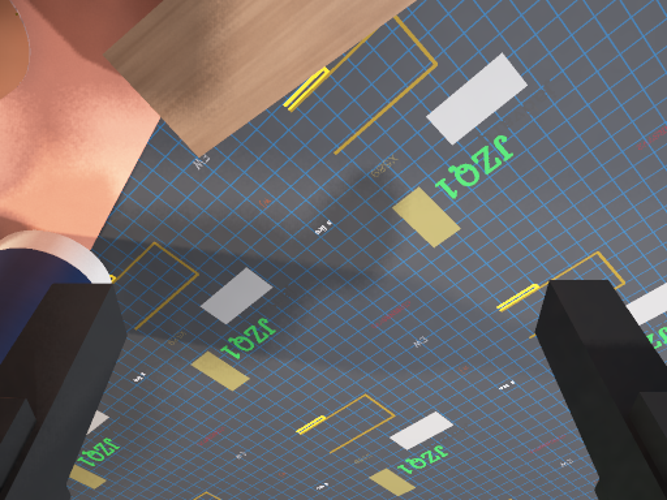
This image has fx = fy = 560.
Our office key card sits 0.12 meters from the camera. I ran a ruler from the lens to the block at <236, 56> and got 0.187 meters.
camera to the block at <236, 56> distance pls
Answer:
0.187 meters
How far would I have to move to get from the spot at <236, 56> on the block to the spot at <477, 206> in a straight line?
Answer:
0.131 meters
